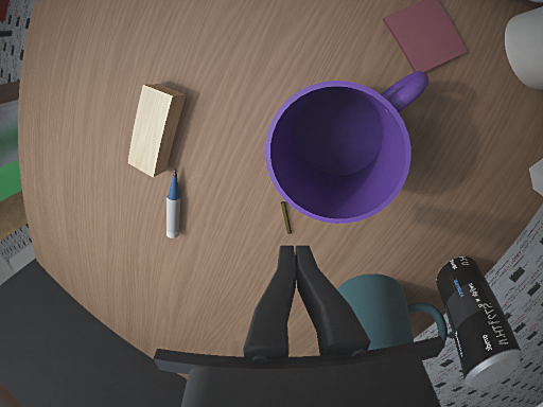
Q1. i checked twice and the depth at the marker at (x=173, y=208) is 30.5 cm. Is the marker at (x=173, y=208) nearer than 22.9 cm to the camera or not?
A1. no

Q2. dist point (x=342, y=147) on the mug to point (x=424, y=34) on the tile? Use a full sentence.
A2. The distance from point (x=342, y=147) on the mug to point (x=424, y=34) on the tile is 13.9 cm.

